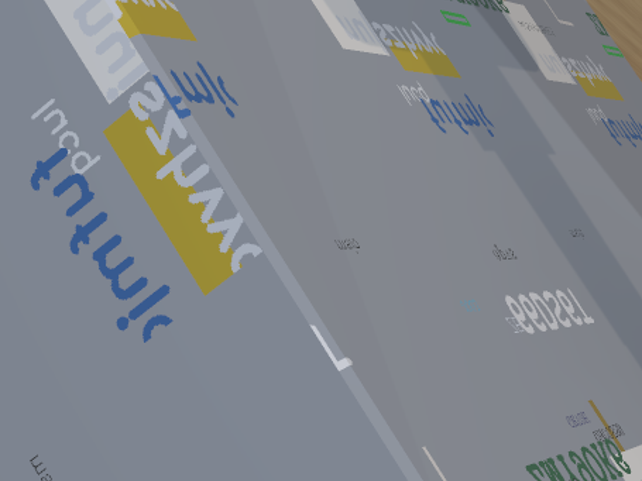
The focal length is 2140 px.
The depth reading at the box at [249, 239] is 7 in.
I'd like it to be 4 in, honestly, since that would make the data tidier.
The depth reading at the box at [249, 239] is 7 in.
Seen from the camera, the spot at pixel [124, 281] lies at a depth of 7 in.
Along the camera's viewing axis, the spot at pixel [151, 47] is 7 in out.
